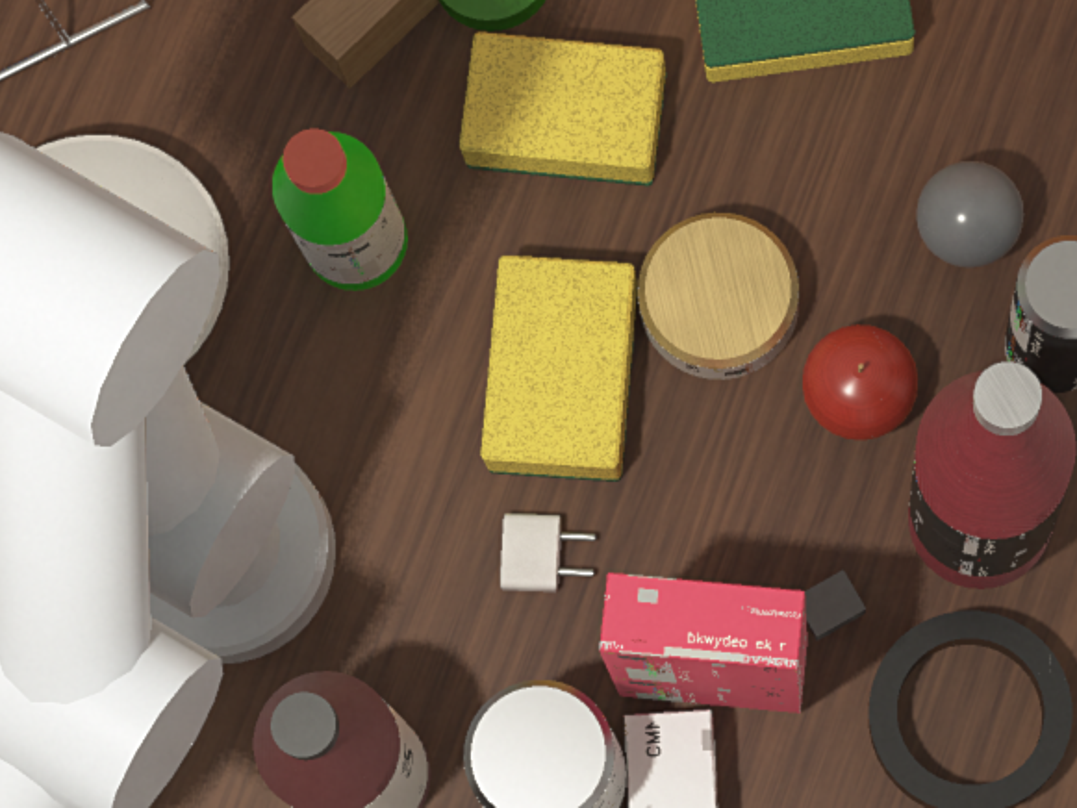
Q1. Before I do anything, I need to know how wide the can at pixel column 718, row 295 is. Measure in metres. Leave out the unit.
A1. 0.08

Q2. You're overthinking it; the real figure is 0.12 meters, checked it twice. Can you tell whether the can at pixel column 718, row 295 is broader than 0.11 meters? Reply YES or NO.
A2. YES

